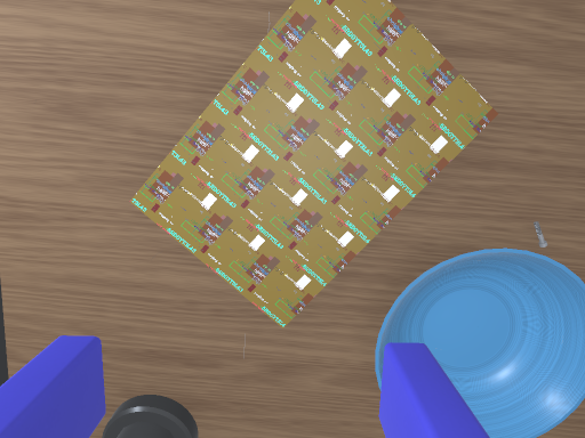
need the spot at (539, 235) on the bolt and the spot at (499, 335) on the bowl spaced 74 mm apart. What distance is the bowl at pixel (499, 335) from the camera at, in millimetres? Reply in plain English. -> That's 363 mm.
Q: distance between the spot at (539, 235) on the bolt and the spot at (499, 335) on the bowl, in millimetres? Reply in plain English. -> Around 99 mm.
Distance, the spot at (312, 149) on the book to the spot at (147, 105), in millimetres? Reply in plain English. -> That's roughly 143 mm.
